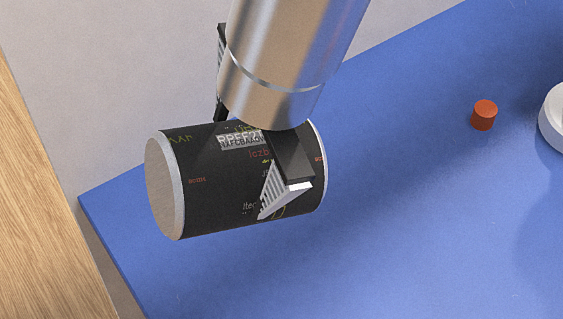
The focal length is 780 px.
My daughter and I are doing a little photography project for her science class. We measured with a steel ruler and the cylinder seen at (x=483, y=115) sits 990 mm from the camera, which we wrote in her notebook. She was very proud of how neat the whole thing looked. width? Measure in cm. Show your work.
Distance from the camera: about 99.0 cm (as stated)
Endpoints: (472, 111), (494, 118)
Span in pixels = sqrt((494 - 472)^2 + (118 - 111)^2) = 23 px
Actual span = distance from the camera * span in pixels / focal length = 99.0 * 23 / 780 = 2.9 cm
